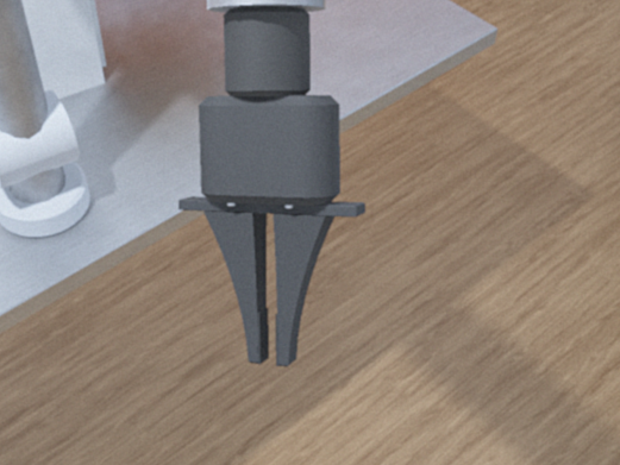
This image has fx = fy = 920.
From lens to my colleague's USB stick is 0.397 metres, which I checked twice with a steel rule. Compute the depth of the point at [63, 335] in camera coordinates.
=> About 1.912 metres.
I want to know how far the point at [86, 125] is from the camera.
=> Looks like 1.179 metres.
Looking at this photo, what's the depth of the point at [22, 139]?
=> 0.965 metres.
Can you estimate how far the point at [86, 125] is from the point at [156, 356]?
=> Roughly 0.806 metres.
